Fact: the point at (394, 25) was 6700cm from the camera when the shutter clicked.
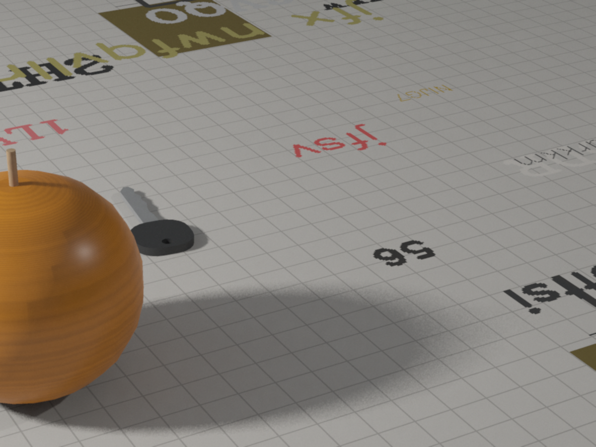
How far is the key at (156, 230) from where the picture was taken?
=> 50.6cm
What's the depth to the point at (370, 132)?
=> 59.2cm
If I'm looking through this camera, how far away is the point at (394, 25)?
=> Roughly 71.1cm. The 6700cm figure must have the wrong number or unit.
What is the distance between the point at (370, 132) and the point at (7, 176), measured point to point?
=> 21.7cm
